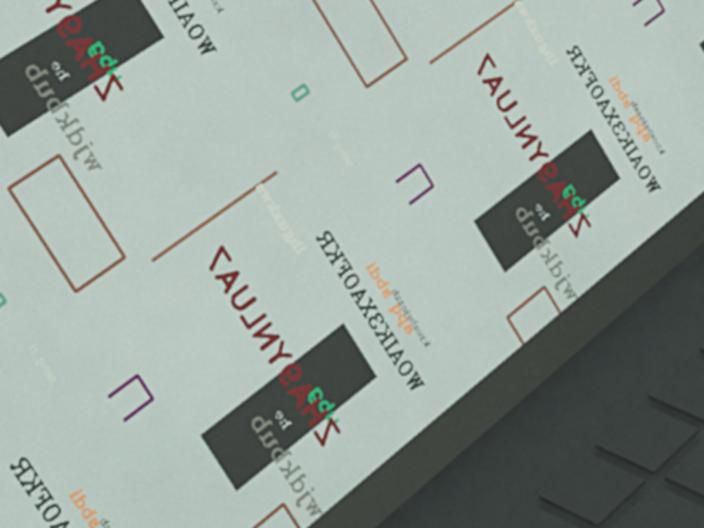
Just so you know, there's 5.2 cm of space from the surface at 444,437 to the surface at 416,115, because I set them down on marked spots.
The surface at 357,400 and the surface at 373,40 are 5.8 cm apart.
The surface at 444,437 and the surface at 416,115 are 5.2 cm apart.
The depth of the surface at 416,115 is 35.6 cm.
